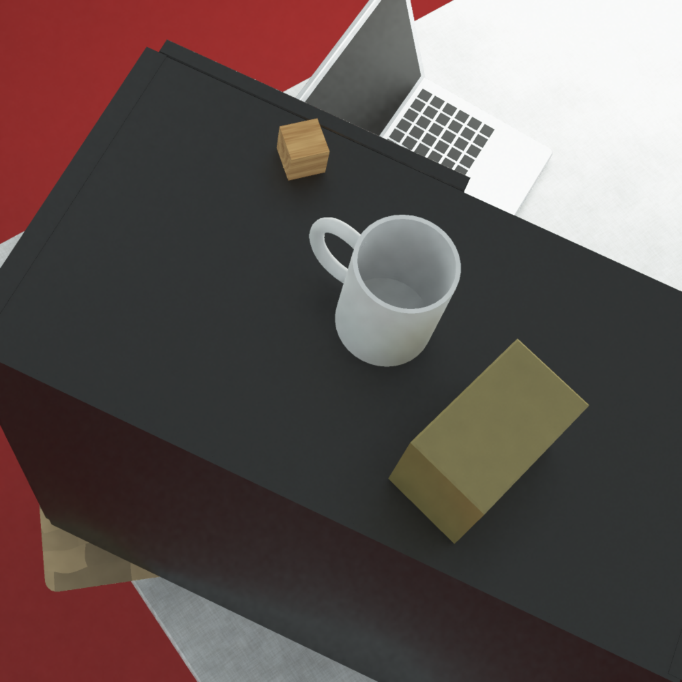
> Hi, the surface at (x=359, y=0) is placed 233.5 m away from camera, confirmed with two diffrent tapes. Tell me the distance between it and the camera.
233.5 m can't be right. It looks like about 233.5 centimeters.
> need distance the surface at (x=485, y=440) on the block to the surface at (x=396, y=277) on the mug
It comes to 16.6 centimeters.
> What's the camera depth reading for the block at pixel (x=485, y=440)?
The camera is 67.8 centimeters from the block at pixel (x=485, y=440).
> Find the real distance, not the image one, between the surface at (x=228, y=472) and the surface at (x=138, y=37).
~167.6 centimeters
